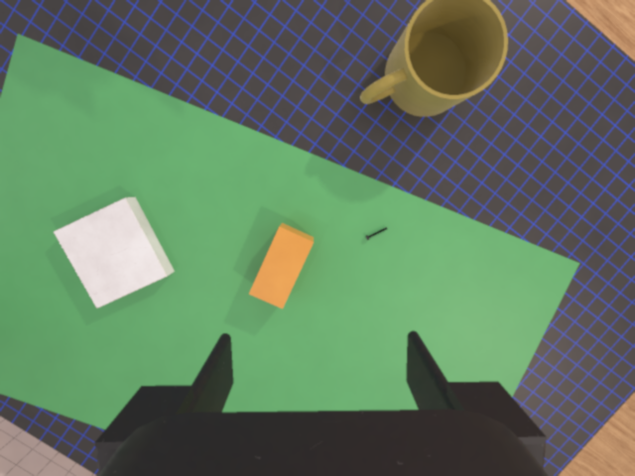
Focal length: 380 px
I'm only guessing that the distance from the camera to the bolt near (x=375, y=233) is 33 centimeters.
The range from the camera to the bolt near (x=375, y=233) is 39 centimeters.
